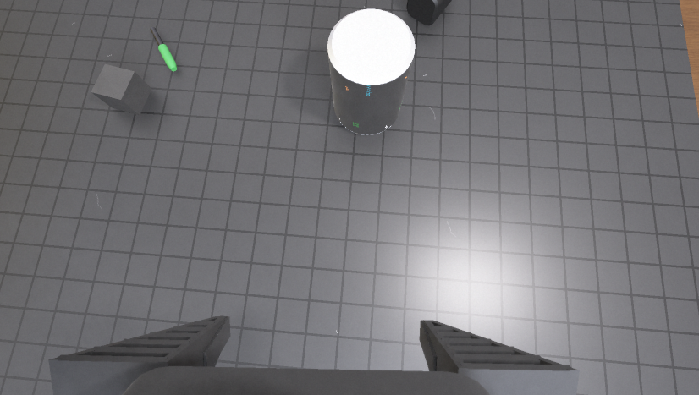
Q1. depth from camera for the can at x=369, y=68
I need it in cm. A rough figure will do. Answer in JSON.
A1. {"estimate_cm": 30}

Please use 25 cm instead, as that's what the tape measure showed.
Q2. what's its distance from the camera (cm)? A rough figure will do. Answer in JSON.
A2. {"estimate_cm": 25}

